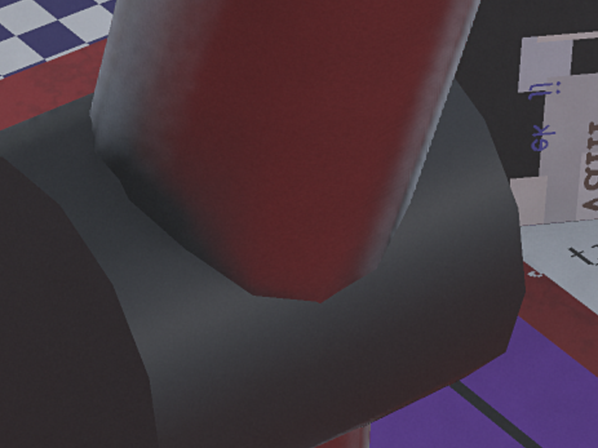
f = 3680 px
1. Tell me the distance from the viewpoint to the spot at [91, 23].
I'd say 2568 millimeters.
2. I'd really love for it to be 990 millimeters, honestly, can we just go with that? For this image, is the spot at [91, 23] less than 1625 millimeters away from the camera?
no
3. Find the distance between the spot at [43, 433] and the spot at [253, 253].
Close to 59 millimeters.
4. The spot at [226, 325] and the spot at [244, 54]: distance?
Looks like 57 millimeters.
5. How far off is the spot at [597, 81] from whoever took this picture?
Depth: 912 millimeters.
